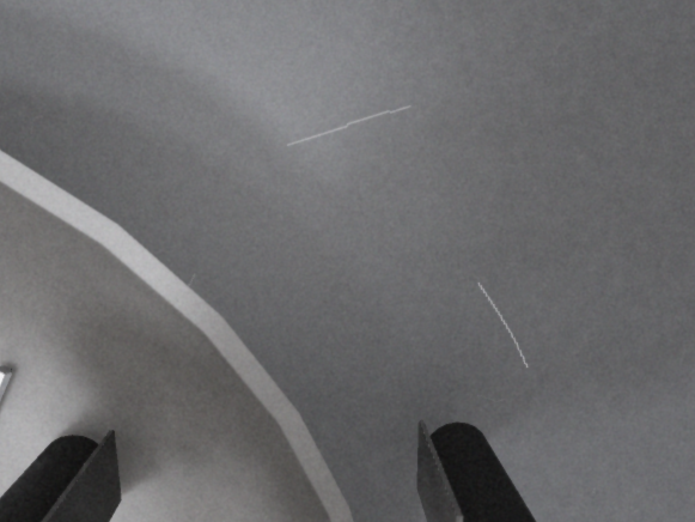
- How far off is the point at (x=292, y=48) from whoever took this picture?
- 9.4 cm
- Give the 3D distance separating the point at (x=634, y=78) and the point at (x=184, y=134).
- 8.6 cm
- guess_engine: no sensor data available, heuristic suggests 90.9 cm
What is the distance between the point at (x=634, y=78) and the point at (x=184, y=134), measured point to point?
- 8.6 cm
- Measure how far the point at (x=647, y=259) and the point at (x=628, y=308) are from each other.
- 1.1 cm
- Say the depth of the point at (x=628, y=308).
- 11.2 cm
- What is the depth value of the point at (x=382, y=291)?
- 10.6 cm
